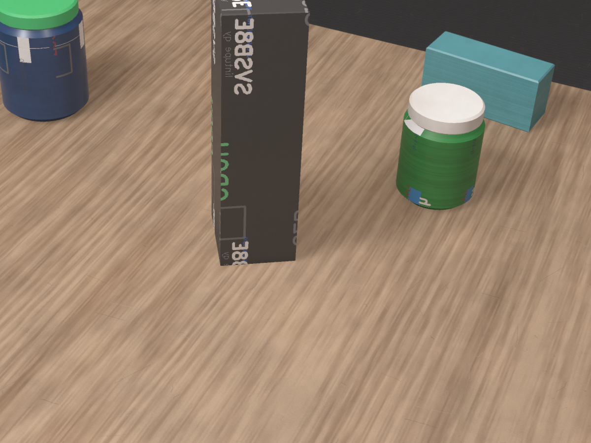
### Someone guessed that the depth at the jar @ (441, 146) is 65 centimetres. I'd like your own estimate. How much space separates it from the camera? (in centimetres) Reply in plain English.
92.2 cm, roughly.

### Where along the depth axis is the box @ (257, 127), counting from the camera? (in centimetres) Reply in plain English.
Estimated at 81.8 cm.

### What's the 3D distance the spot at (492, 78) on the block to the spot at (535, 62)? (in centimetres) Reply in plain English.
That's roughly 4.6 cm.

